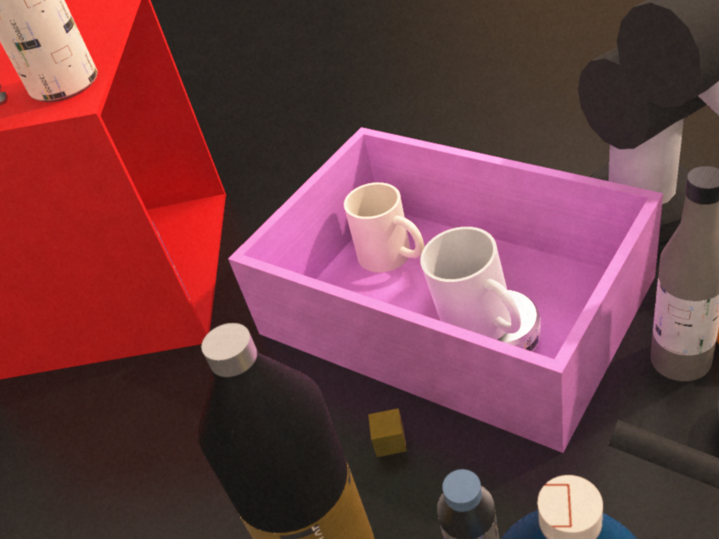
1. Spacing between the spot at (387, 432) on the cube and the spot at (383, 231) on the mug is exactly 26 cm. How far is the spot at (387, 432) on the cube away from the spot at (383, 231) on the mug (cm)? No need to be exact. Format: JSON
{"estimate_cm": 26}
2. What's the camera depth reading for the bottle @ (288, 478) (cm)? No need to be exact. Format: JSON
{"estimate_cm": 52}
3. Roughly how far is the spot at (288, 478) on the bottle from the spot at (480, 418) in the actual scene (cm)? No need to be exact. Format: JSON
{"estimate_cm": 31}
